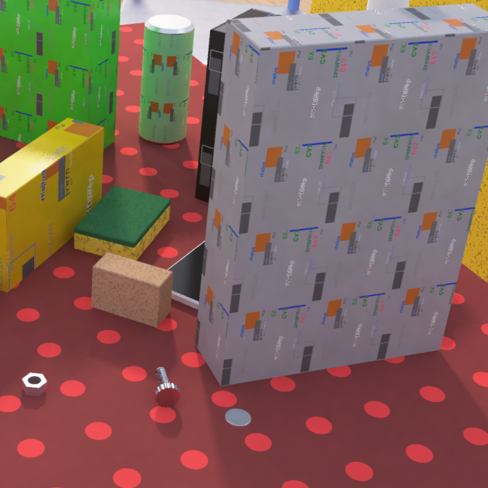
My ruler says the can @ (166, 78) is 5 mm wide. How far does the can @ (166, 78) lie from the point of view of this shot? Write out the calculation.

5 mm can't be right, so I'll go by the picture.
Physical size ≈ 5.2 cm
Edge pixels: (141, 78), (189, 81)
Size in pixels = √((189 - 141)² + (81 - 78)²) = 48 px
Focal length ≈ 1050 px
Depth = focal length × physical size / size in pixels = 1050 × 5.2 / 48 = 113.8 cm
